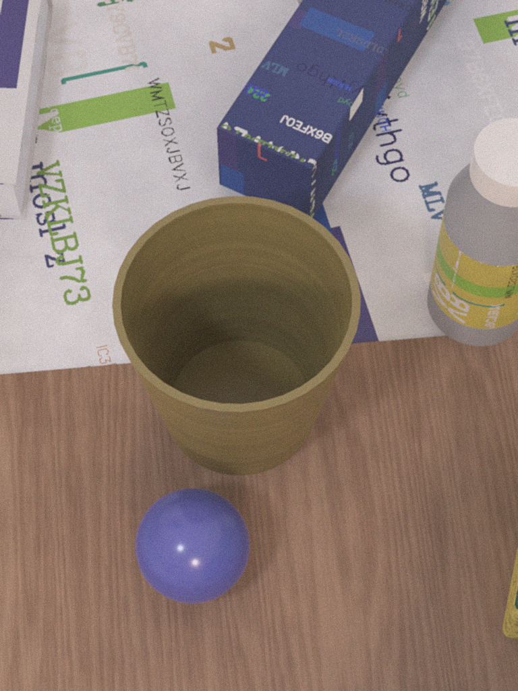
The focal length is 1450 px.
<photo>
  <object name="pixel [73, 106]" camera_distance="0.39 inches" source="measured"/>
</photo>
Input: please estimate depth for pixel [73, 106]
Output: 0.39 inches can't be right. It looks like about 26.3 inches.
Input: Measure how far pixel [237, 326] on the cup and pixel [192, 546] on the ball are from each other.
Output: 4.3 inches.
